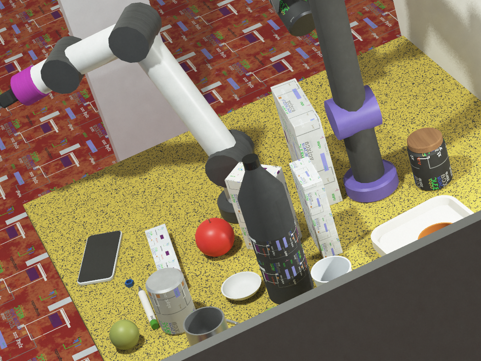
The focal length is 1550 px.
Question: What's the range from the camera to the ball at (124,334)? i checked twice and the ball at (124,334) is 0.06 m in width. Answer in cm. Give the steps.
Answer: Actual span = 6.0 cm, as given
Opposite edges: (109, 334), (139, 334)
Span in pixels = 139 - 109 = 30 px
Depth = focal length · actual span / span in pixels = 1550 · 6.0 / 30 = 310.0 cm
